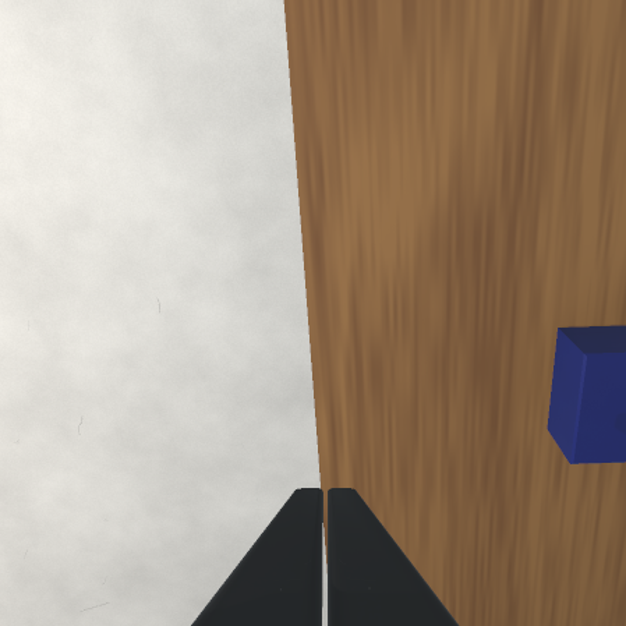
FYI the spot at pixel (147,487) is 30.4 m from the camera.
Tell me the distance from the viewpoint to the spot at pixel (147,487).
30.4 m can't be right. It looks like about 30.4 cm.

